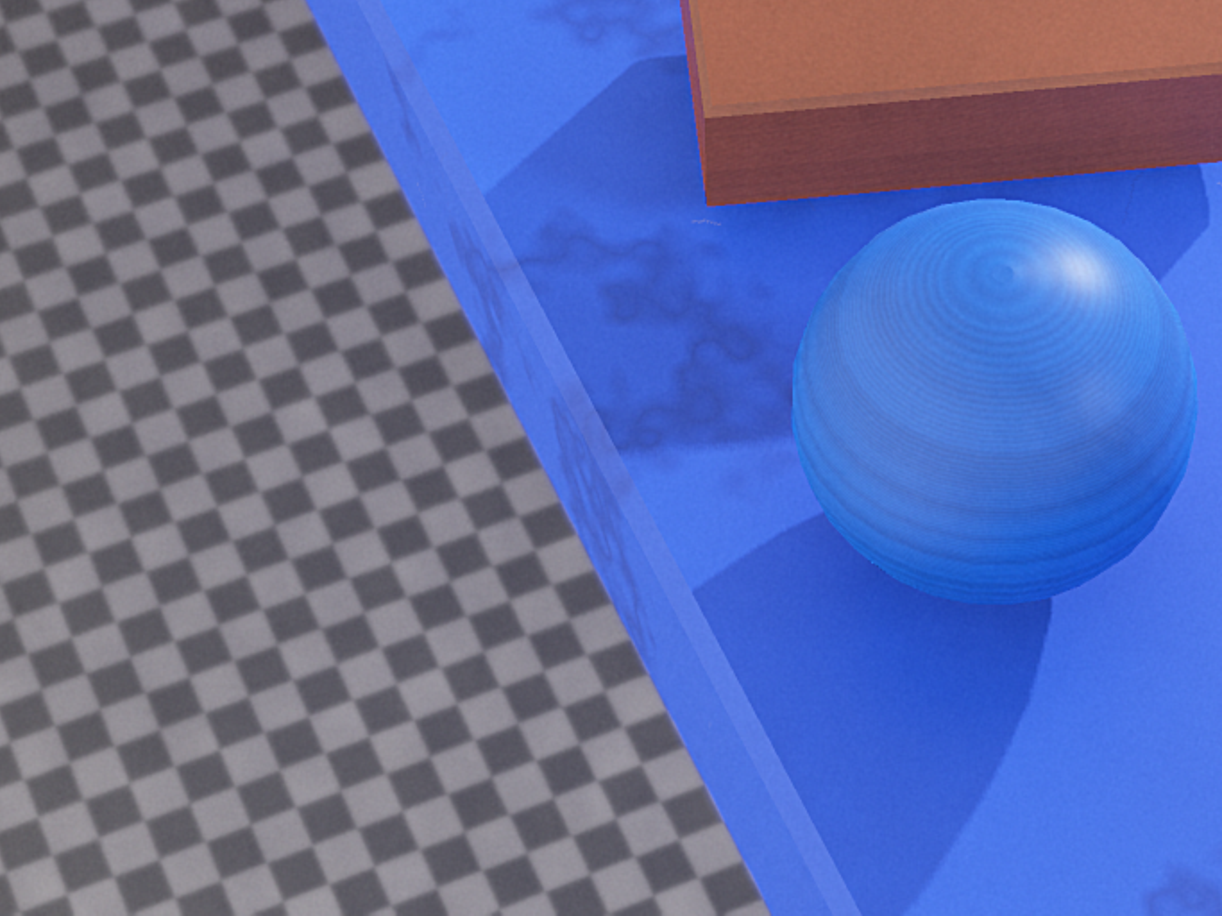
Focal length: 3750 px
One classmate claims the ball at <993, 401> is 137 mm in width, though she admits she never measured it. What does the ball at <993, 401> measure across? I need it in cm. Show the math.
Distance ≈ 36.0 cm
Edges: (793, 401), (1196, 401)
Size in pixels = 1196 − 793 = 403 px
Physical size = distance × size in pixels / focal length = 36.0 × 403 / 3750 = 3.9 cm
